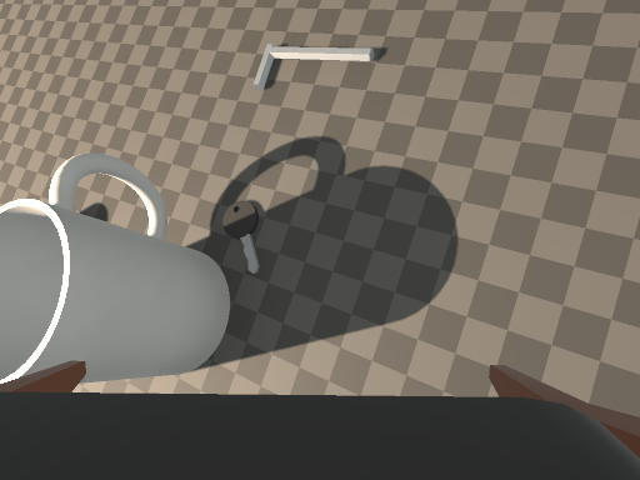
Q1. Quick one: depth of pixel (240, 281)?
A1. 235 mm

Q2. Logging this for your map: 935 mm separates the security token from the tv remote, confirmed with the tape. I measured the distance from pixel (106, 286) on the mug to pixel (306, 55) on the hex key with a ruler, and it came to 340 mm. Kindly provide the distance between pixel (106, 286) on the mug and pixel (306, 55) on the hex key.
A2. 340 mm

